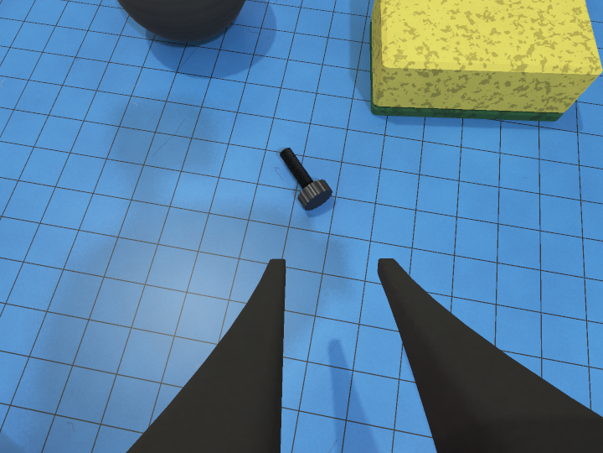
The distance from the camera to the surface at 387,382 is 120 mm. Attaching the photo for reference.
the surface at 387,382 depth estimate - 120 mm
